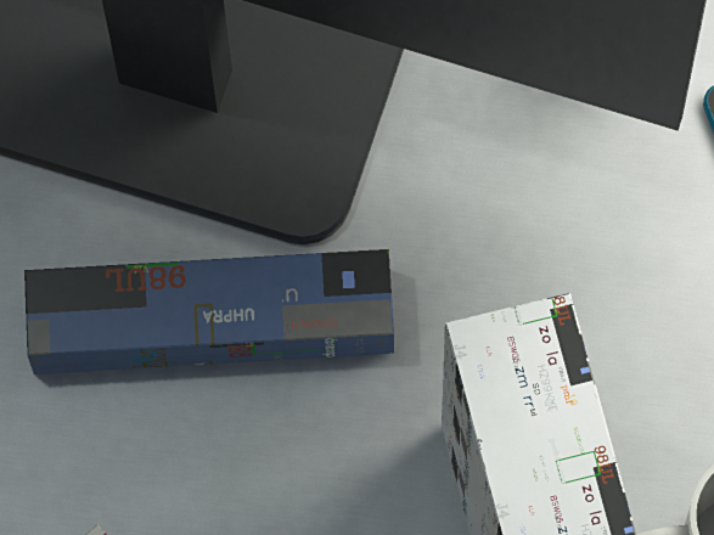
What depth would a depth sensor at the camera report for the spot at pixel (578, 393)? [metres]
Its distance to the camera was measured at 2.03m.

2.03m.

